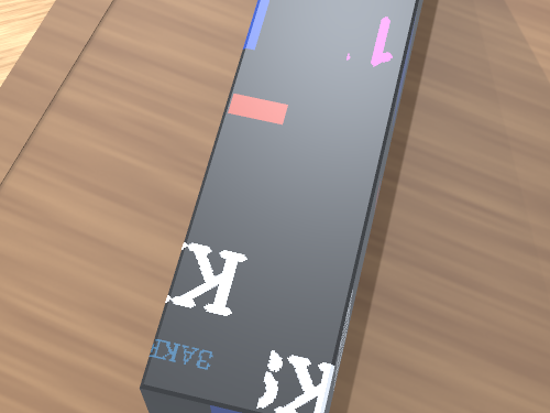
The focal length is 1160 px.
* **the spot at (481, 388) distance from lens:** 289 mm
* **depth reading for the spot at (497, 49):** 331 mm
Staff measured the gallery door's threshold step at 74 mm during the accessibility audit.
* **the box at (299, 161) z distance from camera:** 267 mm
